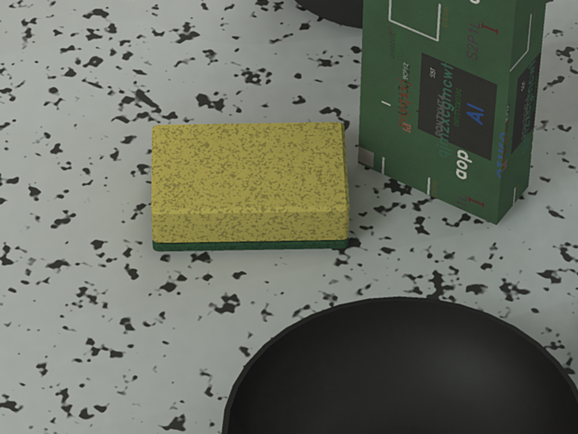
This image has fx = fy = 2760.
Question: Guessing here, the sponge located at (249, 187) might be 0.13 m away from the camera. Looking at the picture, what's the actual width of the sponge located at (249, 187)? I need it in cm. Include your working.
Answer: Depth ≈ 153.3 cm
Edges: (249, 123), (250, 250)
Apparent size = √((250 − 249)² + (250 − 123)²) = 127 px
True size = depth × apparent size ÷ focal length = 153.3 × 127 ÷ 2760 = 7.1 cm
